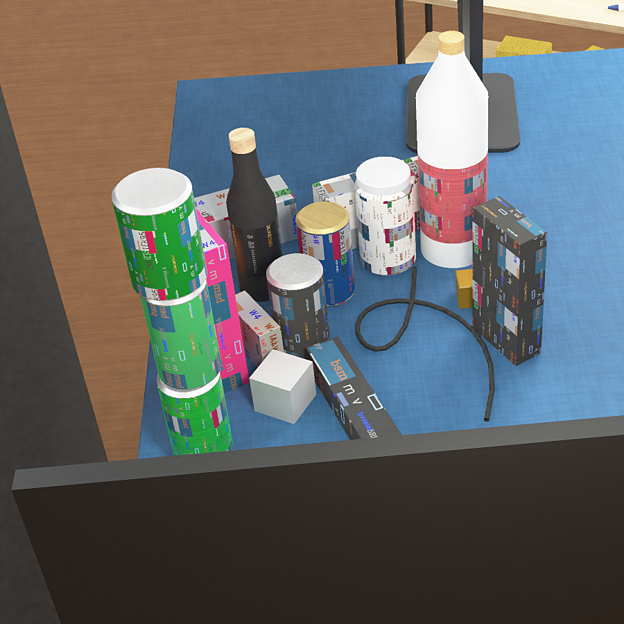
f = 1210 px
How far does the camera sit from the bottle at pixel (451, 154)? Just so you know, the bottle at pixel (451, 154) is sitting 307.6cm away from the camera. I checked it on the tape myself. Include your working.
Depth = 307.6 cm (from the question)
Answer: 307.6 cm
